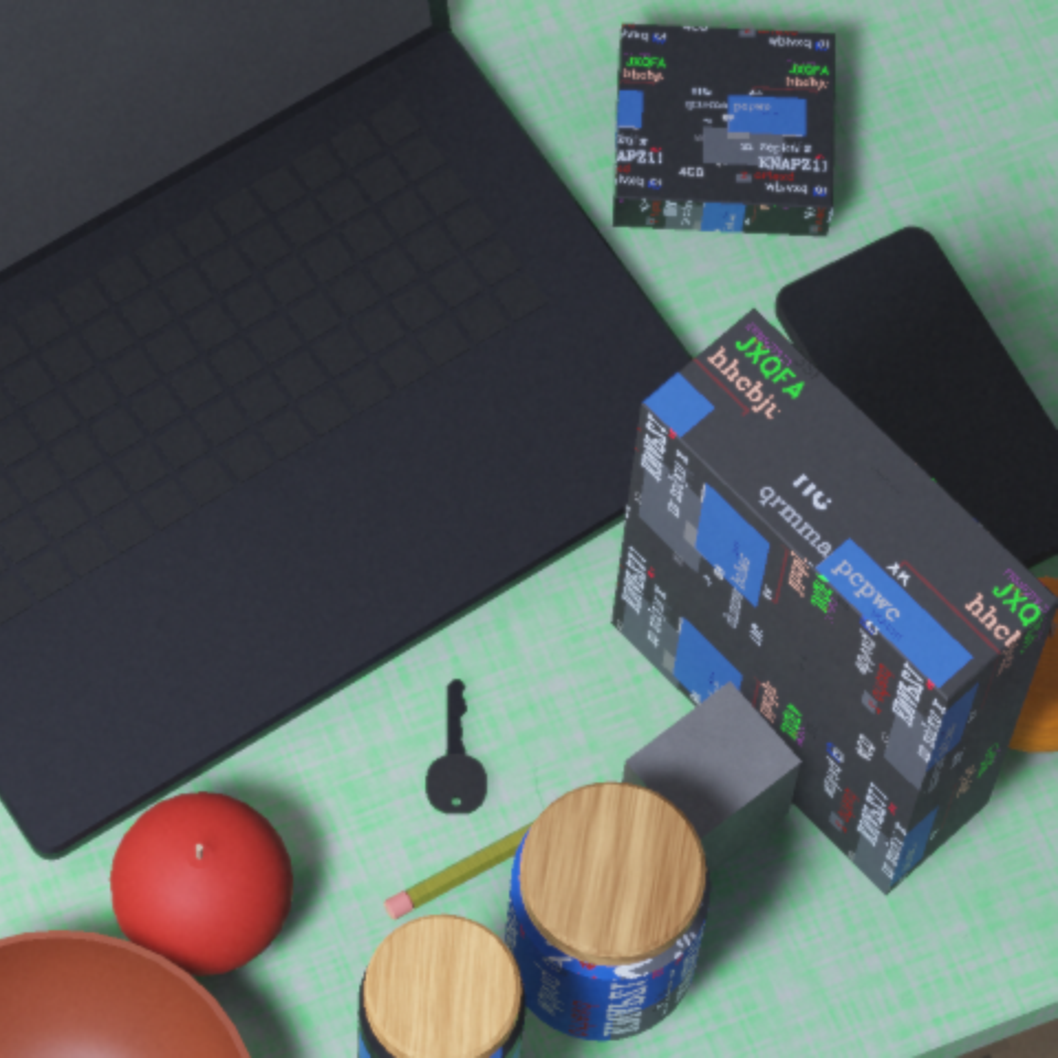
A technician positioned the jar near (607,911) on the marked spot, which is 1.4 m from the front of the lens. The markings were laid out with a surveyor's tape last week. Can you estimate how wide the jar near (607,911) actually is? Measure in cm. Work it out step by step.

Depth ≈ 140.0 cm (as stated)
Opposite edges: (510, 901), (703, 921)
Size in the image = √((703 − 510)² + (921 − 901)²) = 194 px
Focal length ≈ 5120 px
Physical size = depth × size in the image / focal length = 140.0 × 194 / 5120 = 5.3 cm
